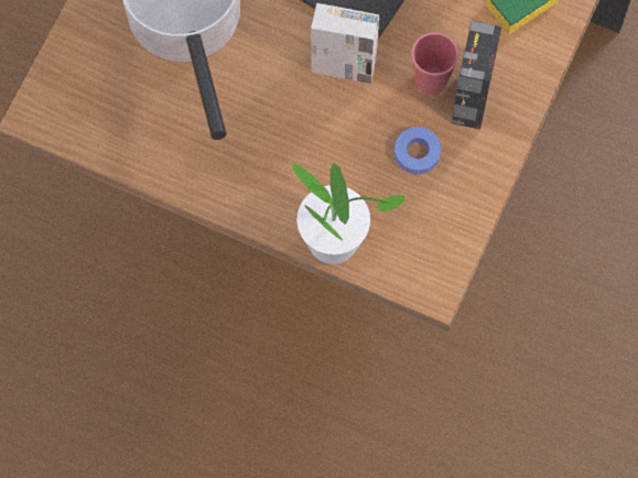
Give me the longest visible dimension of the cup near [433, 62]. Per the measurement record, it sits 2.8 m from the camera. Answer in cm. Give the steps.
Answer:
Depth ~ 280.0 cm (as stated)
Edges: (435, 33), (435, 94)
Apparent size = 94 - 33 = 61 px
Focal length ~ 2030 px
True size = depth * apparent size / focal length = 280.0 * 61 / 2030 = 8.4 cm
